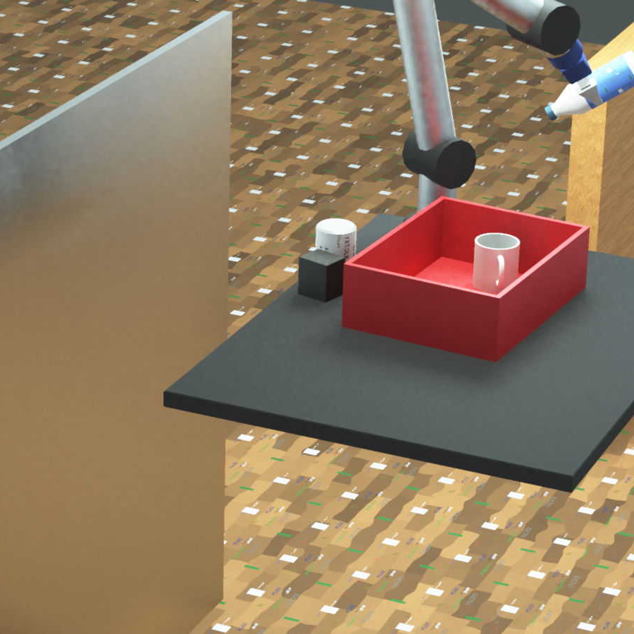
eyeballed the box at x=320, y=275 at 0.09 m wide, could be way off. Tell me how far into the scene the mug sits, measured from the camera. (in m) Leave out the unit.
5.02
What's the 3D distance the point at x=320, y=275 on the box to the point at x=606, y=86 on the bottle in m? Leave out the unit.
0.78
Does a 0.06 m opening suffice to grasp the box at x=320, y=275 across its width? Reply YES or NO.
NO.
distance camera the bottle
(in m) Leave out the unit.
5.38
